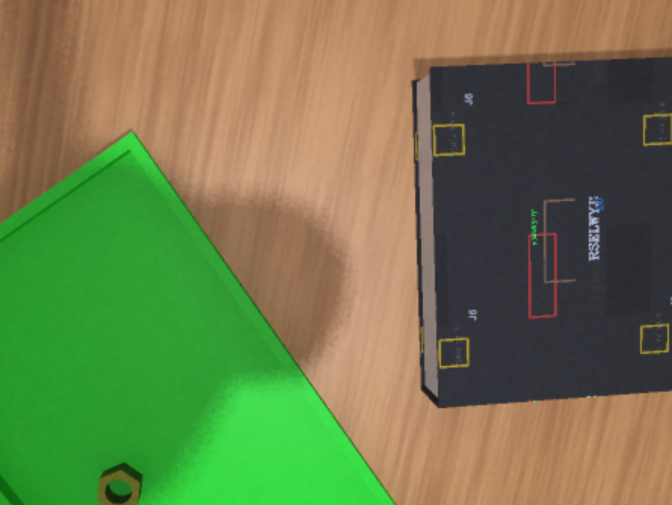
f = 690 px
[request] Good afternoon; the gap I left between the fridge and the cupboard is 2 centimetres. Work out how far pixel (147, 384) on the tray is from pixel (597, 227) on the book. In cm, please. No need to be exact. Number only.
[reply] 22
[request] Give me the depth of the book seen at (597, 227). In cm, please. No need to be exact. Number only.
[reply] 32
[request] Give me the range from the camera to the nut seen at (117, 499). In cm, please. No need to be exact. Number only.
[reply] 32
